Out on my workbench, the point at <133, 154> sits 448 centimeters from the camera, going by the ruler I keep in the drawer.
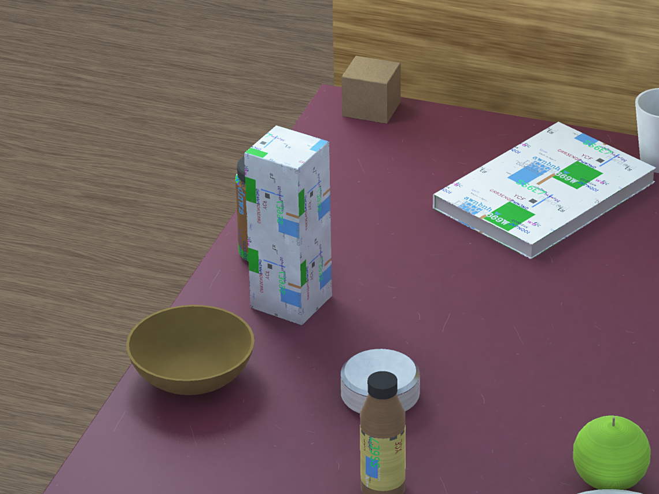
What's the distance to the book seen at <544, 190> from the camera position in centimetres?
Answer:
approx. 304 centimeters
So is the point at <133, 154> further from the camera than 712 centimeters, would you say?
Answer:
no
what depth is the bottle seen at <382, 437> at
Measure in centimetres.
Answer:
approx. 255 centimeters
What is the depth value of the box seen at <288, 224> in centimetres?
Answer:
approx. 279 centimeters
